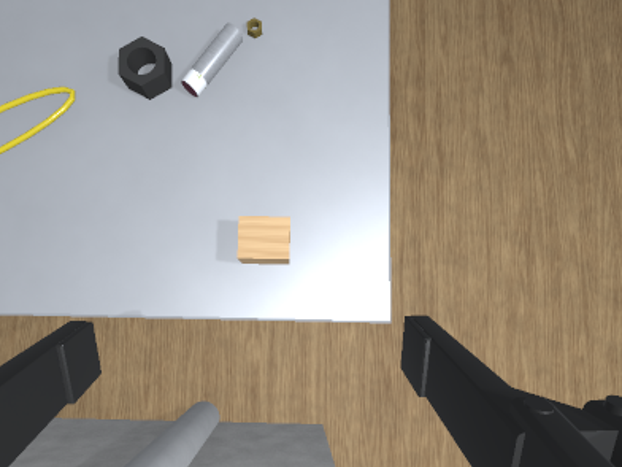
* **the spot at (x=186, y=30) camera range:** 35.6 cm.
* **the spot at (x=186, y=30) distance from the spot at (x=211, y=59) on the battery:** 5.2 cm.
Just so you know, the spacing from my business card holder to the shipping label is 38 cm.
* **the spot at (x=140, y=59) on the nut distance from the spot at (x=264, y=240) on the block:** 20 cm.
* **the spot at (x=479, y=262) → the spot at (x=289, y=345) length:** 59.6 cm.
